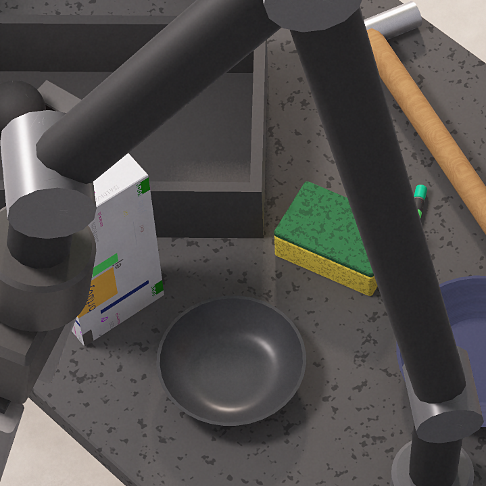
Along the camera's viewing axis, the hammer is 1.73 m out.
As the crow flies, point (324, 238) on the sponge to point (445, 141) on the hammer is 0.16 m.
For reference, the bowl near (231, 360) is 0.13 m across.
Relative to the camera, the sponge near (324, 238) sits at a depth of 1.67 m.
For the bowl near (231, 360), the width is 0.13 m.
